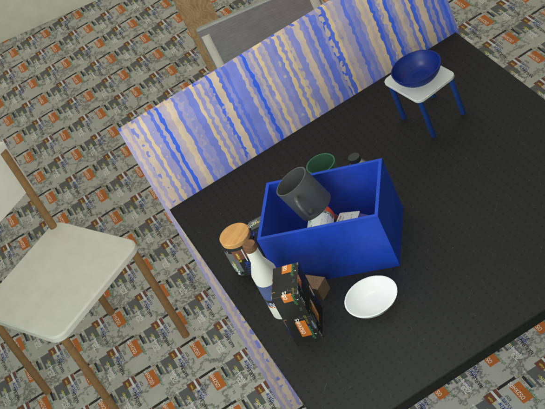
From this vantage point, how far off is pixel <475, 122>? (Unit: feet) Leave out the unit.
11.2

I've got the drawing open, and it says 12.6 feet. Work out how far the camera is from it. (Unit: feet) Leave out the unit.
12.6

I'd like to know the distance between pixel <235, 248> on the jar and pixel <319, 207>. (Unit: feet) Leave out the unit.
0.9

